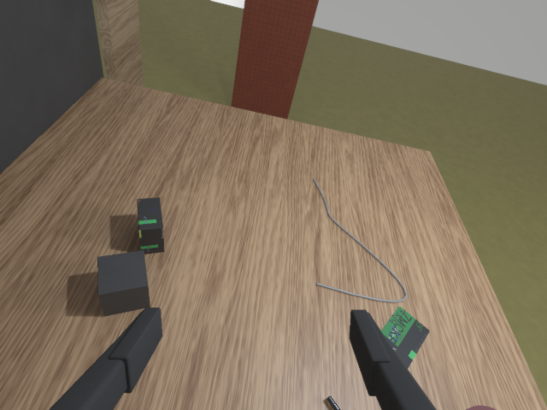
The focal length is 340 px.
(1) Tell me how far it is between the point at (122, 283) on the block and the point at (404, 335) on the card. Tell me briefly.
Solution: It comes to 15.5 inches.
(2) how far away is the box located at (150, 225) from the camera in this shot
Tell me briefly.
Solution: Roughly 18.2 inches from the viewpoint.
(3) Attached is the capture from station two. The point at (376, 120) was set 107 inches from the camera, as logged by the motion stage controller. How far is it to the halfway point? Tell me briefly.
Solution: That would be 53.5 inches.
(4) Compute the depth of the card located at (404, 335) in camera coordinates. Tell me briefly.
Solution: 19.3 inches.
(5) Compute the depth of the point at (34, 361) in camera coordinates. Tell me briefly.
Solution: That's 14.7 inches.
